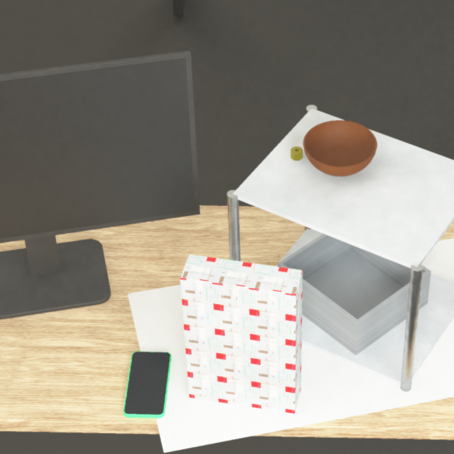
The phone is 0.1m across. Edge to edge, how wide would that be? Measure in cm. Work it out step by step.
True span = 10.0 cm (from the question)
Answer: 10.0 cm
